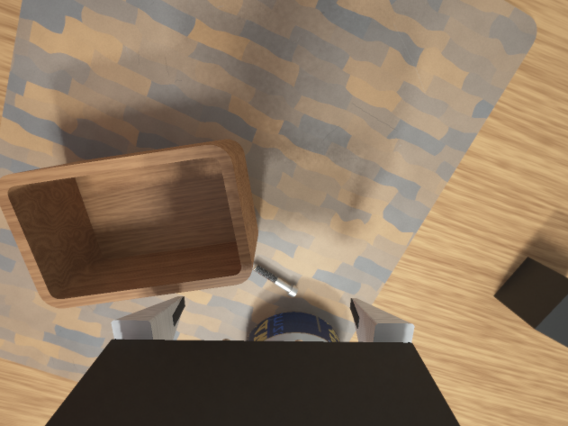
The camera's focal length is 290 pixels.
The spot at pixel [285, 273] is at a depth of 24 cm.
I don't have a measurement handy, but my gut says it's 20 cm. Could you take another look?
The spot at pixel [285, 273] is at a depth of 24 cm.
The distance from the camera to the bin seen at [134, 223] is 22 cm.
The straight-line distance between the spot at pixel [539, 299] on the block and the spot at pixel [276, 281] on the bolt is 20 cm.
